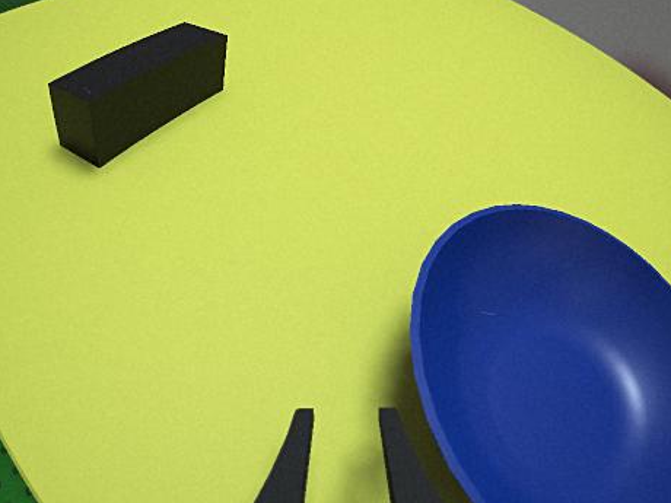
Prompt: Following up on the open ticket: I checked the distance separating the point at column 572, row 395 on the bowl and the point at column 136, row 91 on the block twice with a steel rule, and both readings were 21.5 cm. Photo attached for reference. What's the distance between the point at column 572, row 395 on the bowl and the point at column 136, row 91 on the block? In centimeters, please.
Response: 21.5

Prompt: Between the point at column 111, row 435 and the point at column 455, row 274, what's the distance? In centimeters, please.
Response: 11.8

